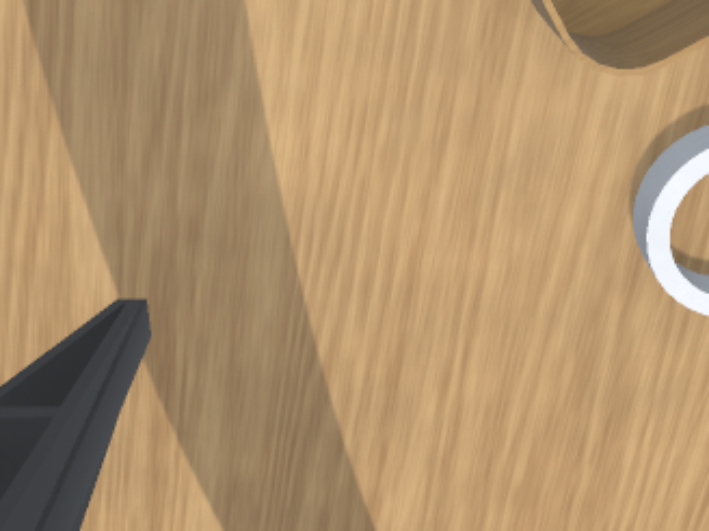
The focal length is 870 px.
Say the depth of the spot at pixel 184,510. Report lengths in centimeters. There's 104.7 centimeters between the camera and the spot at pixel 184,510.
The camera is 104.7 centimeters from the spot at pixel 184,510.

